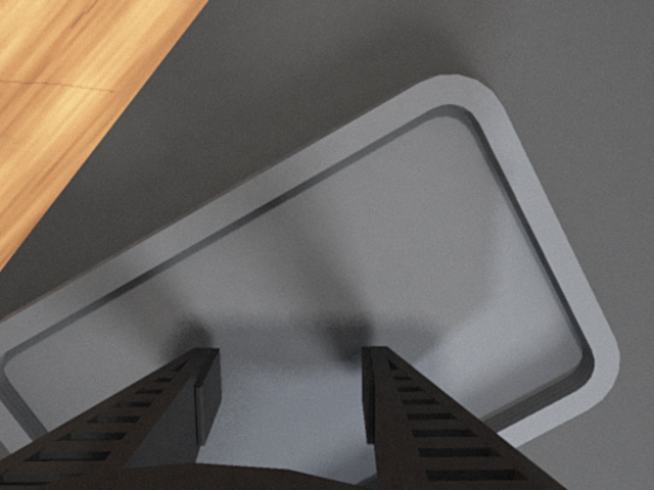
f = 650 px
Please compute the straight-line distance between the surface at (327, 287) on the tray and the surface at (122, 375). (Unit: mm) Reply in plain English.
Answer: The direct distance between the surface at (327, 287) on the tray and the surface at (122, 375) works out to 57 mm.
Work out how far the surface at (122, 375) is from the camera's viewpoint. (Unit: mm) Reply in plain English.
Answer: The z-distance from the camera to the surface at (122, 375) is 165 mm.
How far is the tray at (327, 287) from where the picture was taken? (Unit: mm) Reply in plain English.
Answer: The camera sees the tray at (327, 287) at a depth of 162 mm.
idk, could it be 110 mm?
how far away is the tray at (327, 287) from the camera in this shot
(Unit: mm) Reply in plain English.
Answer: Seen from the camera, the tray at (327, 287) lies at a depth of 162 mm.
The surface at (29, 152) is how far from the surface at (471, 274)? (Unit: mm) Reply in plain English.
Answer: Measured point to point, the surface at (471, 274) and the surface at (29, 152) are 112 mm apart.
